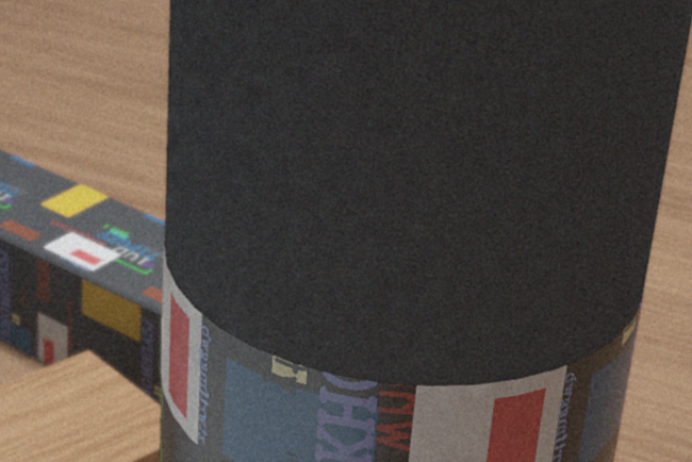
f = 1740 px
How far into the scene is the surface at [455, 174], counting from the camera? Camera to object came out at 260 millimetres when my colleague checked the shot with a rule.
260 millimetres
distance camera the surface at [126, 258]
529 millimetres
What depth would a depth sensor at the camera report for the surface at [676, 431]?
538 millimetres
